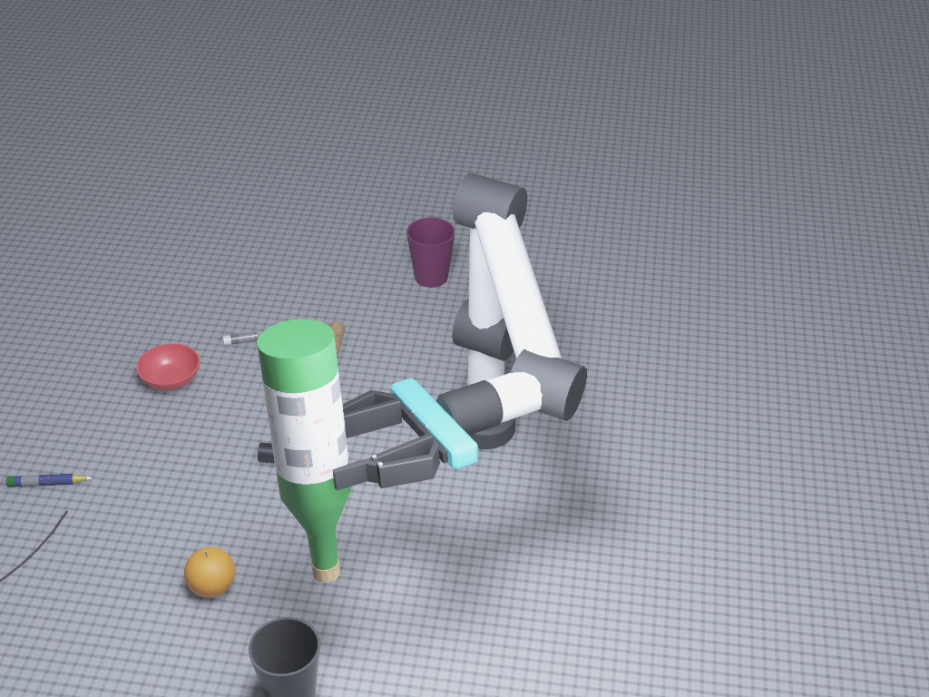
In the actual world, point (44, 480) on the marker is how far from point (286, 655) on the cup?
approximately 46 centimeters
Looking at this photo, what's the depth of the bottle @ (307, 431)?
approximately 133 centimeters
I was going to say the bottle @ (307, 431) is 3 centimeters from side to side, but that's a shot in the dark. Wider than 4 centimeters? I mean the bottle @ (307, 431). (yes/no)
yes
